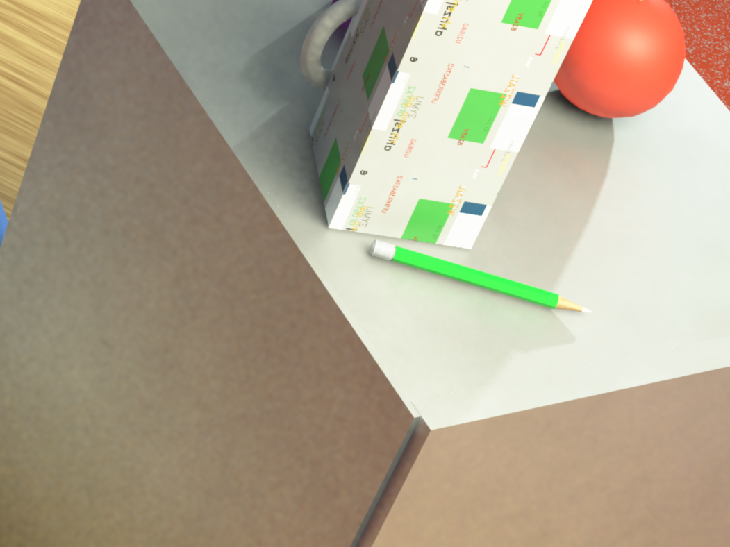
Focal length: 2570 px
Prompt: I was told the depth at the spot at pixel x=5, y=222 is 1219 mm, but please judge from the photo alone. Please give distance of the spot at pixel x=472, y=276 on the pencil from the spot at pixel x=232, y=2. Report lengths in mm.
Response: 212

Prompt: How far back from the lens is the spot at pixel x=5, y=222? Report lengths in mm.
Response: 1830

